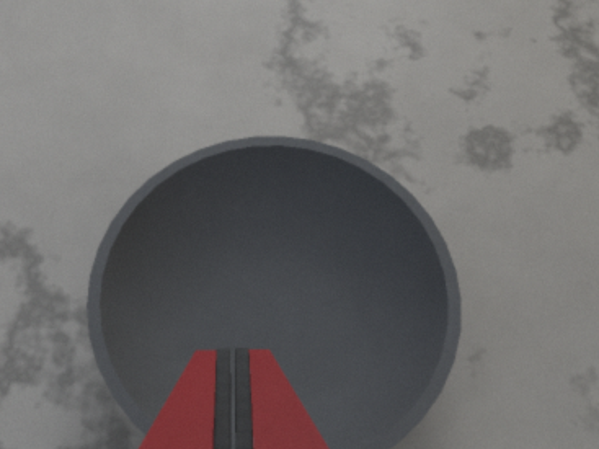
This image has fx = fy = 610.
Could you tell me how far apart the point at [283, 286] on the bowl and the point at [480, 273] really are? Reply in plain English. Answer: ~5.6 centimeters
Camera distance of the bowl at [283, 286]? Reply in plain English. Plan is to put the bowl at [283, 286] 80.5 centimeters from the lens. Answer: That's 16.4 centimeters.
